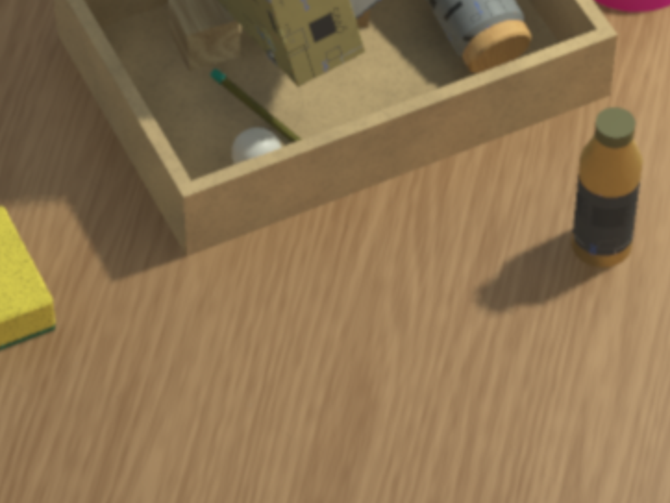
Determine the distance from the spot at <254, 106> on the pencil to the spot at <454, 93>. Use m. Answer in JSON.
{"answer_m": 0.18}
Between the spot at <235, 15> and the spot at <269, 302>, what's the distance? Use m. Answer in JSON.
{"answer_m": 0.25}
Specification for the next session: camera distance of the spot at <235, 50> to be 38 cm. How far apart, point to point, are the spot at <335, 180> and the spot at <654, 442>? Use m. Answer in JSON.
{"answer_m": 0.33}
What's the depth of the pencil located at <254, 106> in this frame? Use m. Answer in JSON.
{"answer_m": 2.56}
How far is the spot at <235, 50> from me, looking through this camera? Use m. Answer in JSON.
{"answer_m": 2.6}
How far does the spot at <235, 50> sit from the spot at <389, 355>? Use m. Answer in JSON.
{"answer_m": 0.33}
